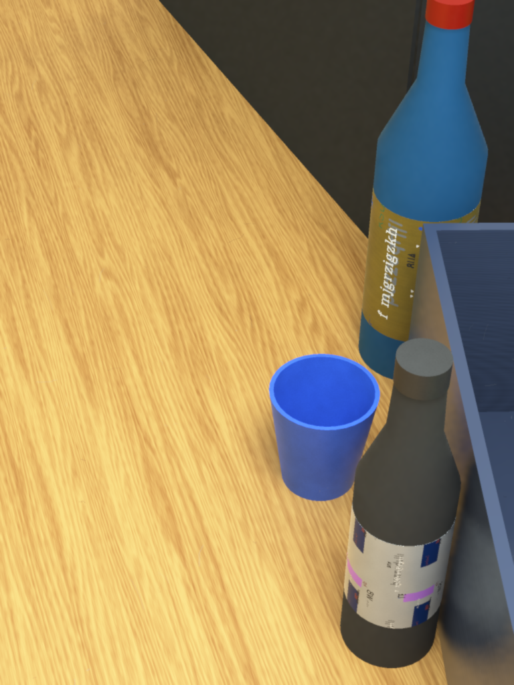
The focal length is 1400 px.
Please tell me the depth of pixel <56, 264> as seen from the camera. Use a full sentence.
Along the camera's viewing axis, pixel <56, 264> is 45.5 inches out.
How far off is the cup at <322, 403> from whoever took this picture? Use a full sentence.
The depth of the cup at <322, 403> is 38.5 inches.
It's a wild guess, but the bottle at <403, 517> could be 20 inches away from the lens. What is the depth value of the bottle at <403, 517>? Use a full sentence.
The bottle at <403, 517> sits 30.4 inches from the camera.
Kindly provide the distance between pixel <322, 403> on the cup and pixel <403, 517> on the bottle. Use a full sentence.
The direct distance between pixel <322, 403> on the cup and pixel <403, 517> on the bottle works out to 8.5 inches.
